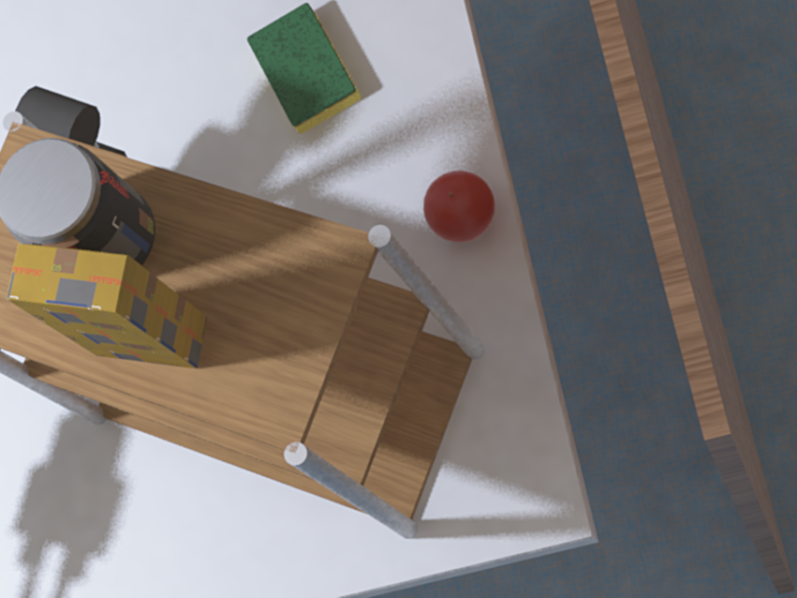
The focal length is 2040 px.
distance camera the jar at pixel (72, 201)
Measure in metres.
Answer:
1.55
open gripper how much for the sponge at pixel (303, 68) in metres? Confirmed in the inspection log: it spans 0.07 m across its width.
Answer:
0.07
